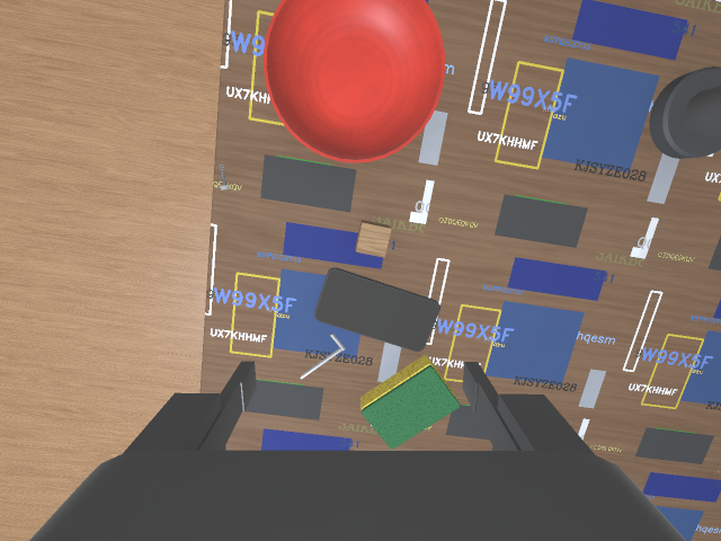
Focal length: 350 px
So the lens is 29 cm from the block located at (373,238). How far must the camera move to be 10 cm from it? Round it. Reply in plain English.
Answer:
It works out to 19 cm.
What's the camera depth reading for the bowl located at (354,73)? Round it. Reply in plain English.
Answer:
The camera is 28 cm from the bowl located at (354,73).
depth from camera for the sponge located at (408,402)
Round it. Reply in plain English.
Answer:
It's 33 cm away.
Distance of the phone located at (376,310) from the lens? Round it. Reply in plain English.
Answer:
The camera is 32 cm from the phone located at (376,310).
